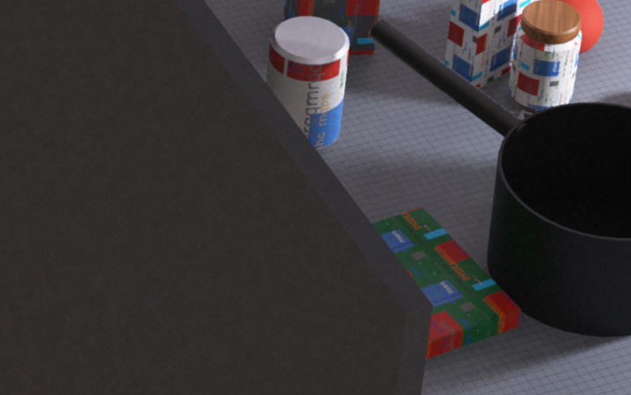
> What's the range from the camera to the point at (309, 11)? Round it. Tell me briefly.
Roughly 3.6 m from the viewpoint.
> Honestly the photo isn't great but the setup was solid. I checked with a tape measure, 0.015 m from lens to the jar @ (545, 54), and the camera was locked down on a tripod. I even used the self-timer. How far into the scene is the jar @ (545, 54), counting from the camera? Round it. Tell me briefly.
About 3.5 m, going by the photo. Is 0.015 m a typo?
